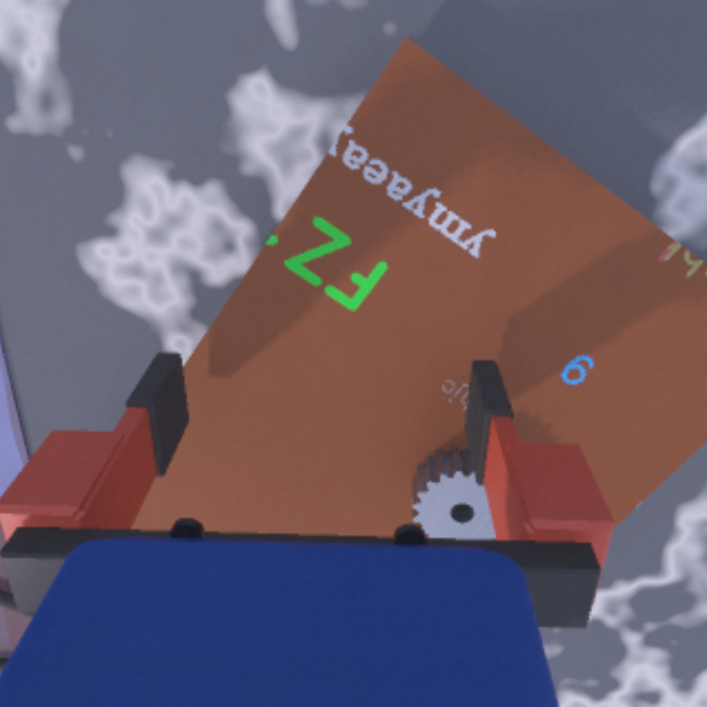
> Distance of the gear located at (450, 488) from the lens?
~15.2 centimeters
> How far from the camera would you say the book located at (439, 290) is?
~14 centimeters
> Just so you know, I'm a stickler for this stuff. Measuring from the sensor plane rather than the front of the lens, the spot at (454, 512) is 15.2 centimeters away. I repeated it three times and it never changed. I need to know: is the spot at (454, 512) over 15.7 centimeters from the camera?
No
